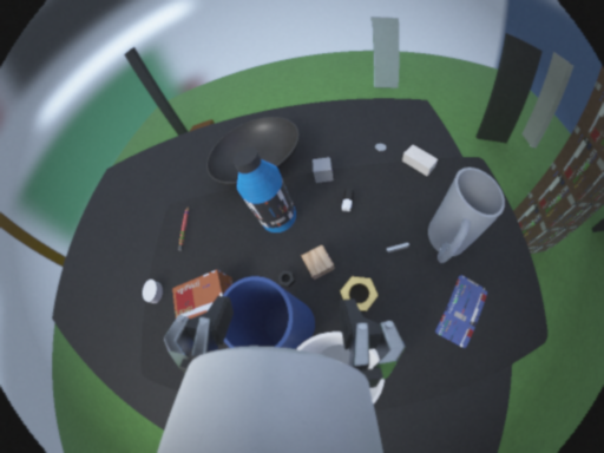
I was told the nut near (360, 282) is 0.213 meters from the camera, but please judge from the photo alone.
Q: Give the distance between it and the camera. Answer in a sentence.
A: The distance between the lens and the nut near (360, 282) is 0.237 meters.
